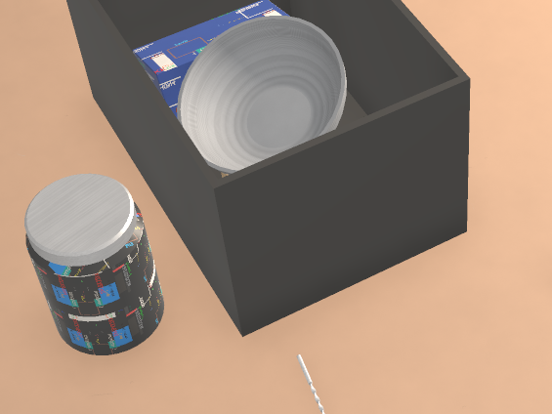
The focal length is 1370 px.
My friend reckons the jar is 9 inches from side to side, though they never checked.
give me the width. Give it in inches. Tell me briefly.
Around 3.1 inches, I'd say.
